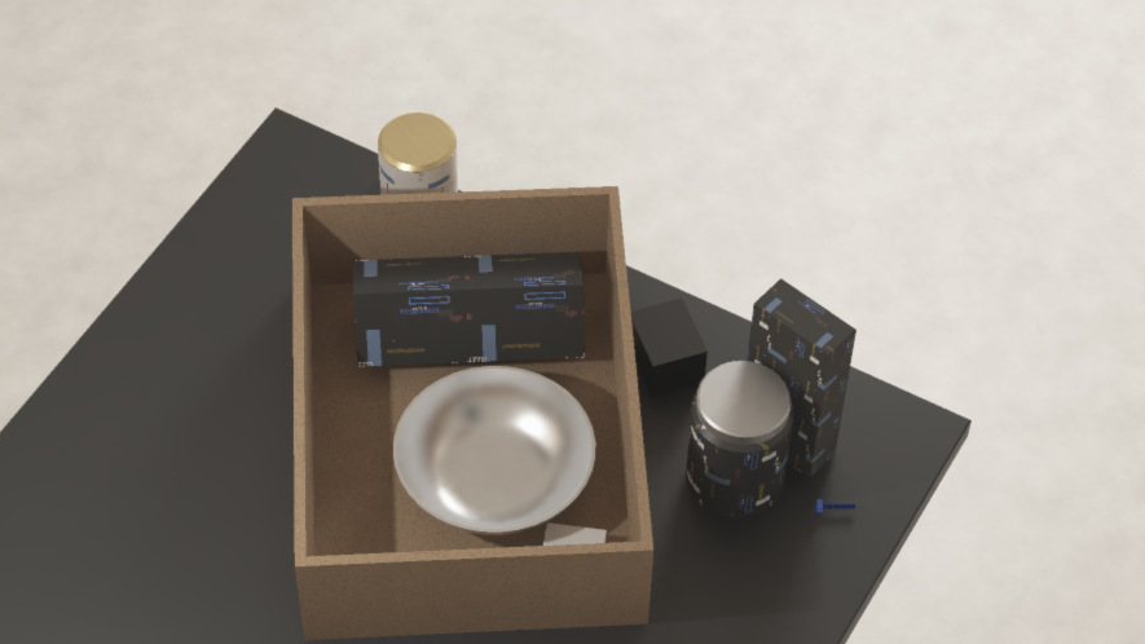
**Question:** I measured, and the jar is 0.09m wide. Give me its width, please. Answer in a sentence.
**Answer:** The stated value is 0.09m.

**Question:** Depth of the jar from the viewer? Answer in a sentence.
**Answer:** It's 2.38m away.

